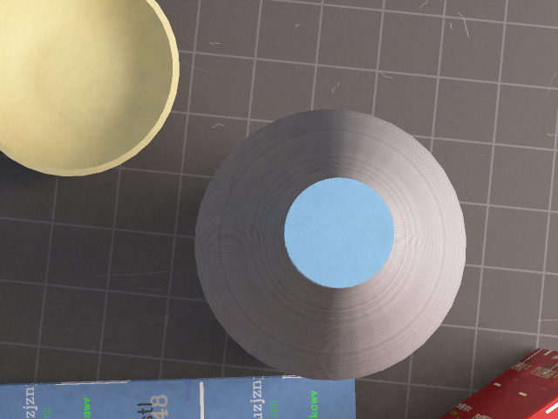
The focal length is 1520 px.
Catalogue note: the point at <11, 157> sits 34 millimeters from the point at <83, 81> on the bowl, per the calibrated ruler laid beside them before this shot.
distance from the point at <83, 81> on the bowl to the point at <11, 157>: 34 millimeters.
